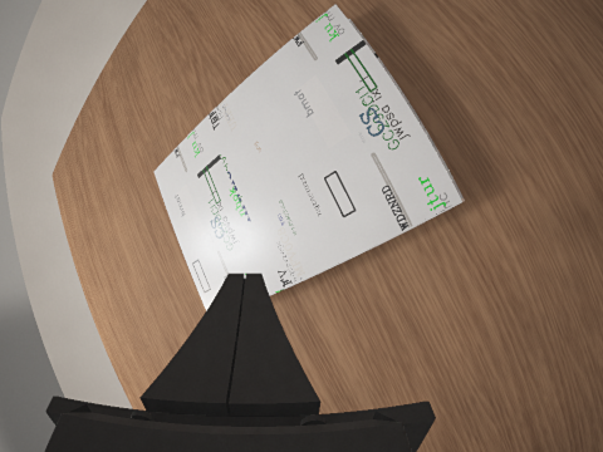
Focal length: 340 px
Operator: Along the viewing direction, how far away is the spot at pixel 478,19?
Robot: 16.4 centimeters
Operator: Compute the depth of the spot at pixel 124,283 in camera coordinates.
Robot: 38 centimeters
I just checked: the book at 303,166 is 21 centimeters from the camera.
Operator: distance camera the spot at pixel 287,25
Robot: 23.1 centimeters
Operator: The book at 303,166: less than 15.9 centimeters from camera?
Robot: no
